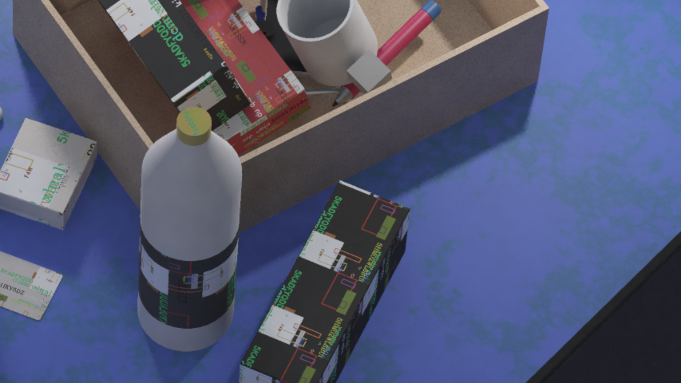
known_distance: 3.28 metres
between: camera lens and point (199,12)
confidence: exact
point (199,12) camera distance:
3.28 metres
